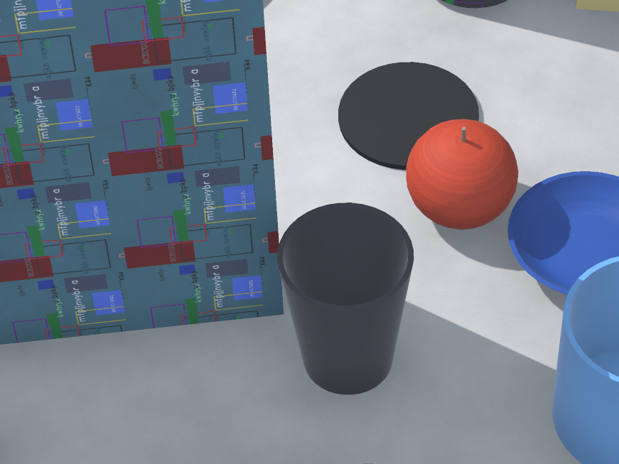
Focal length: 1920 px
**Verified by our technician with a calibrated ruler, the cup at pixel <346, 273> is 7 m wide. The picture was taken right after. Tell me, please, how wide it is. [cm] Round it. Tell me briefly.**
7 m can't be right. It looks like about 7 cm.

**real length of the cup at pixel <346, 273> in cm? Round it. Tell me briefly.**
Roughly 11 cm at its longest.

